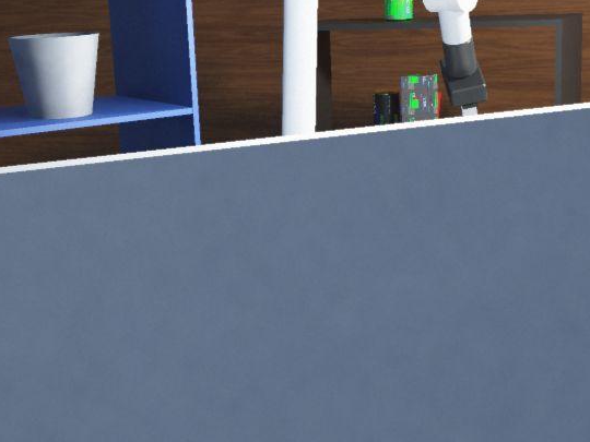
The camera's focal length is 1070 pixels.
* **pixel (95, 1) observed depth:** 388.2 centimeters.
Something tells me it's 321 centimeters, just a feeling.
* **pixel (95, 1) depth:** 388.2 centimeters.
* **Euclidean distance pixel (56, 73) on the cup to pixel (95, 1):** 301.3 centimeters.
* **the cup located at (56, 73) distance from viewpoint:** 98.6 centimeters.
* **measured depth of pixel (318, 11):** 354 centimeters.
